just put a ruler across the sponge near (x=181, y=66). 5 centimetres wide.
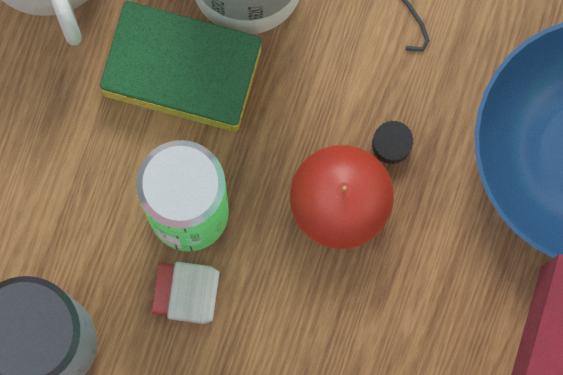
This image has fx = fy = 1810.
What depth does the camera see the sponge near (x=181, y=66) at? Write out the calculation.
Actual size ~ 5.0 cm (given)
Opposite edges: (167, 113), (193, 18)
Size in the image = sqrt((193 - 167)**2 + (113 - 18)**2) = 98 px
Distance = focal length * actual size / size in the image = 1810 * 5.0 / 98 = 92.3 cm
